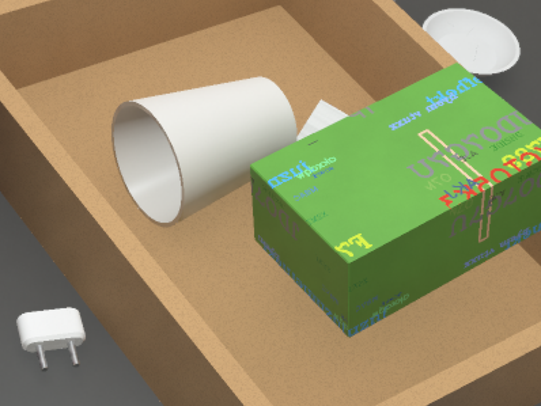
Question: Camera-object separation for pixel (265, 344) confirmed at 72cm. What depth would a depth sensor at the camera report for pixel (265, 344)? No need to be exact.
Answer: Using the given value, 72cm.

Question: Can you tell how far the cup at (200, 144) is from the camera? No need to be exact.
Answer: It's 73cm away.

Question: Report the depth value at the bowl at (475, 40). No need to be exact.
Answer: The depth is 91cm.

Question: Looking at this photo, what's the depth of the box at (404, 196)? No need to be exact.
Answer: The depth is 68cm.

